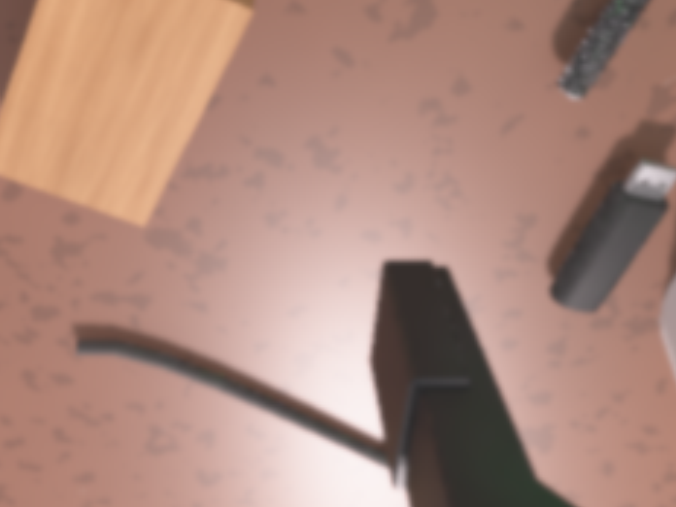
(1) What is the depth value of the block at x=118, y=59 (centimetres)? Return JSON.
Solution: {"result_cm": 12.6}
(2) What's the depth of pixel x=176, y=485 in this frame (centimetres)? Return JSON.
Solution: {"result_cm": 23.2}
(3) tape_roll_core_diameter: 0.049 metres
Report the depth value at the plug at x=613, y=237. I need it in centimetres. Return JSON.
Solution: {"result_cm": 17.1}
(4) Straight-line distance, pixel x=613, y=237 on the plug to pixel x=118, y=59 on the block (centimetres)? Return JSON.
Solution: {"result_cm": 10.2}
